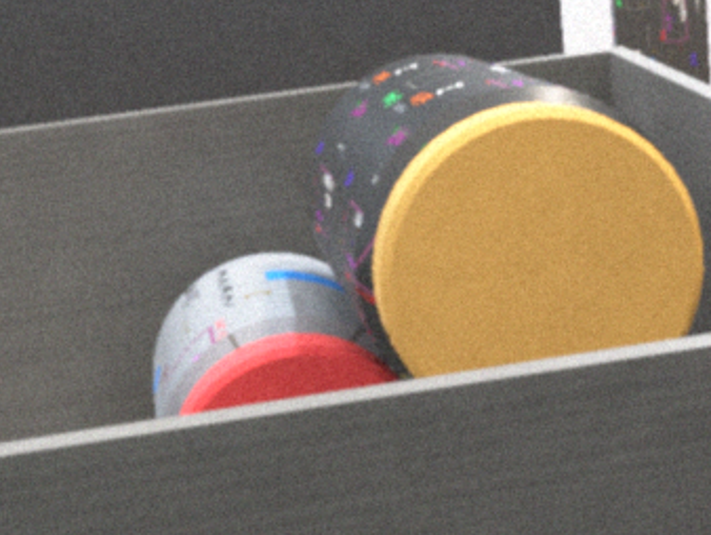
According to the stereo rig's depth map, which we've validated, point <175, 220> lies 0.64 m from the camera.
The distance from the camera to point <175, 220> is 0.64 m.
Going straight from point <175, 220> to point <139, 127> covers 0.037 m.
